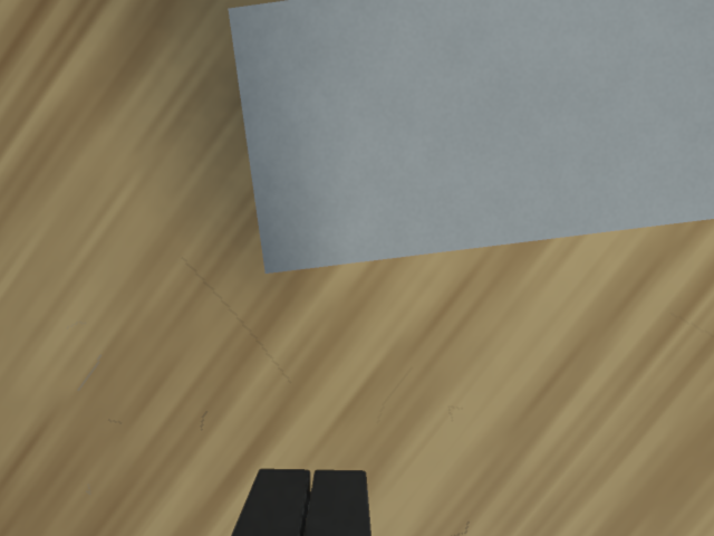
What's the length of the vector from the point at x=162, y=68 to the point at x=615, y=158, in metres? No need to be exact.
about 0.09 metres
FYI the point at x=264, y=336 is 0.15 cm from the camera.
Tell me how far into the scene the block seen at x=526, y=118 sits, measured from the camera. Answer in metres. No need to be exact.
about 0.11 metres
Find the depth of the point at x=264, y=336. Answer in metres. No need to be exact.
About 0.15 metres, going by the photo. Is 0.15 cm a typo?
